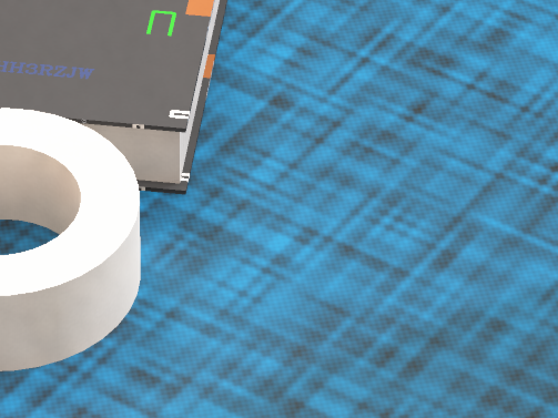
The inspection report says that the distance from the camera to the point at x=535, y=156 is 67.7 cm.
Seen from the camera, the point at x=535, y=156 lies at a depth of 67.7 cm.
